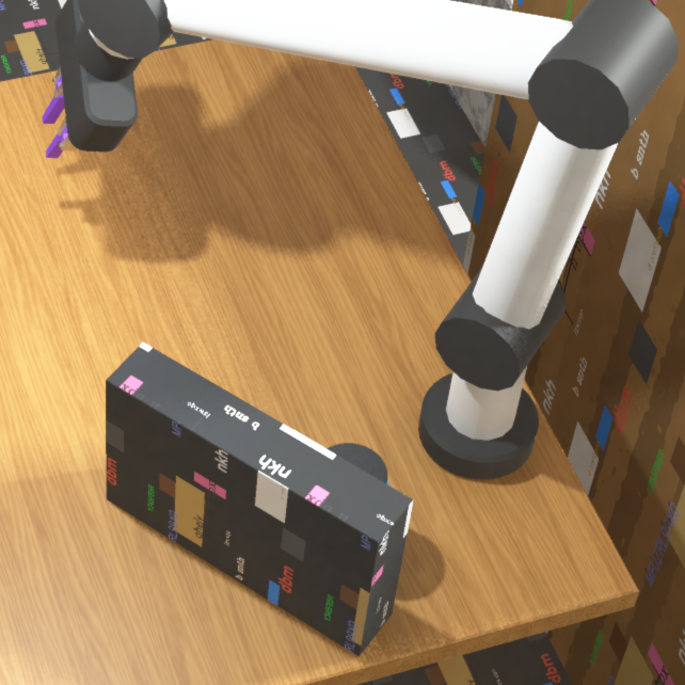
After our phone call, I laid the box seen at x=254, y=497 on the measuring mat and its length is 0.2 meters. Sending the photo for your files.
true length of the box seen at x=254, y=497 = 0.2 meters
